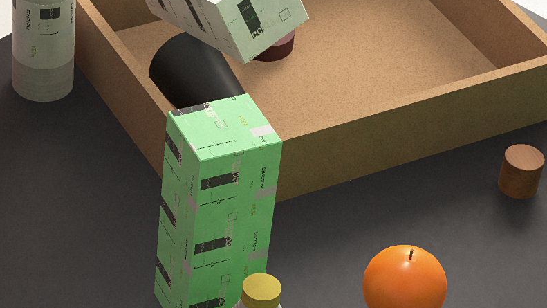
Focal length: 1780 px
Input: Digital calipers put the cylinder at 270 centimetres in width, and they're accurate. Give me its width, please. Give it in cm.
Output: About 4 centimetres, going by the photo. Is 270 centimetres a typo?
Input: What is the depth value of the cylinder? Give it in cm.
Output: about 164 centimetres
